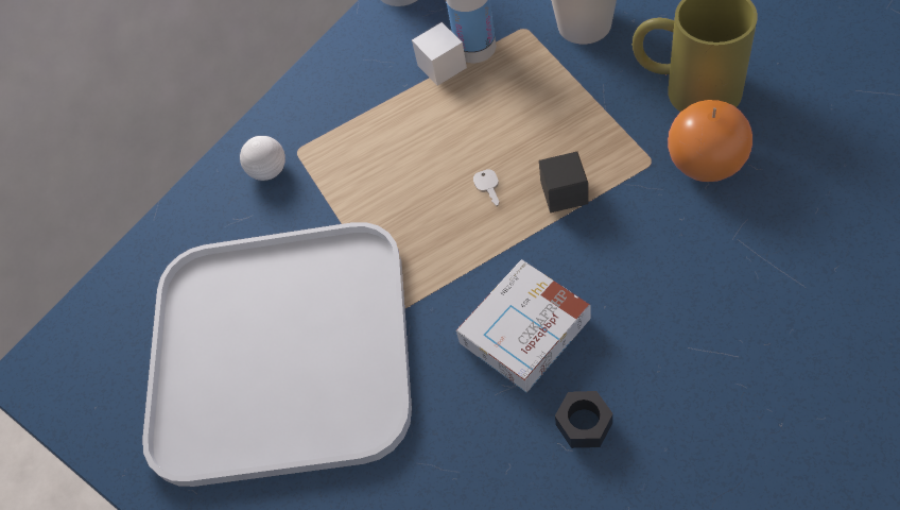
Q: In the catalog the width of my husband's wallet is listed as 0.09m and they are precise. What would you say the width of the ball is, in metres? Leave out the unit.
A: 0.041
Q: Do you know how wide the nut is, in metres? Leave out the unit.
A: 0.043
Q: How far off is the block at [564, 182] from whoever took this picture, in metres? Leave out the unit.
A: 0.806
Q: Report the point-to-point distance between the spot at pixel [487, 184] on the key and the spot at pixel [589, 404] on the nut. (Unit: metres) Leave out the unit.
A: 0.239
